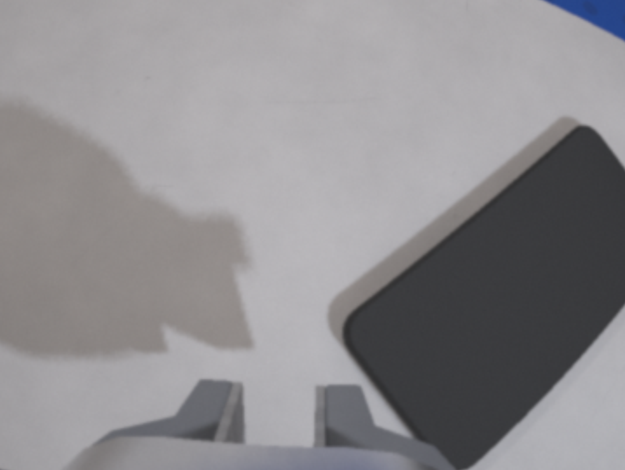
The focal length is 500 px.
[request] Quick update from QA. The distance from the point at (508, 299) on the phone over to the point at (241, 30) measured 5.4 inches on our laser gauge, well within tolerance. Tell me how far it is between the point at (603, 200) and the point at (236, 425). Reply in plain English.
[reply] Straight line: 6.1 inches.
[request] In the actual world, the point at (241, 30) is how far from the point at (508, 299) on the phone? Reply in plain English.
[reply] You said it's 5.4 inches.
